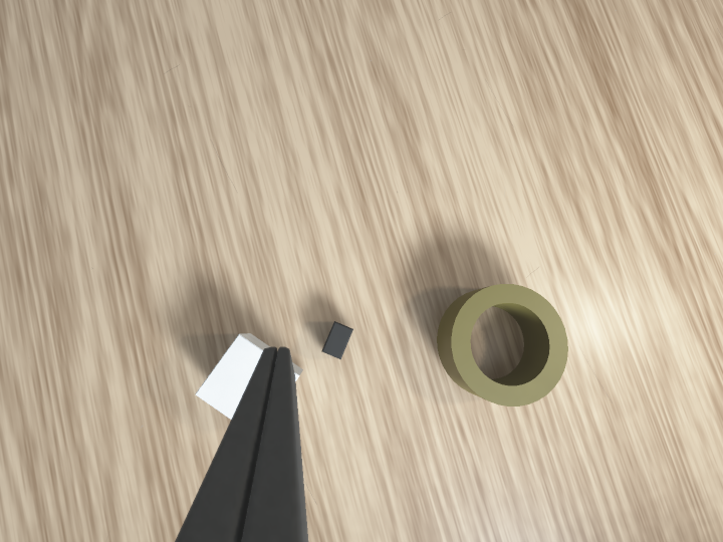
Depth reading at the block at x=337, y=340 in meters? 0.364
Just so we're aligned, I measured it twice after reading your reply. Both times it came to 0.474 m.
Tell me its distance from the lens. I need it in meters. 0.474
